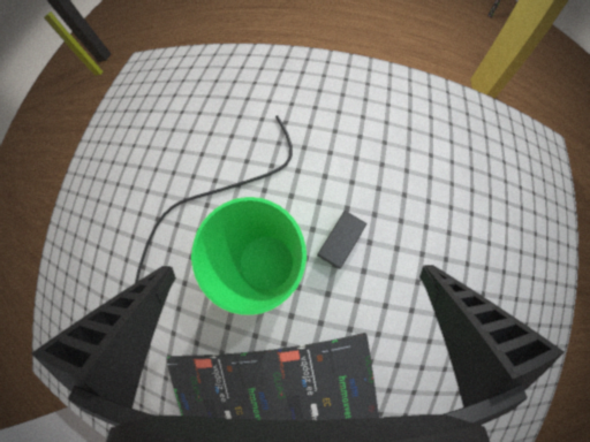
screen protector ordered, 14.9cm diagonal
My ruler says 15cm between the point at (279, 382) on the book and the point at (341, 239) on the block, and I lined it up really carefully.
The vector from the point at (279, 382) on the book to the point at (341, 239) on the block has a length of 15cm.
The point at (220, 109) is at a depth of 29.9cm.
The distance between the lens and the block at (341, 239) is 23.4cm.
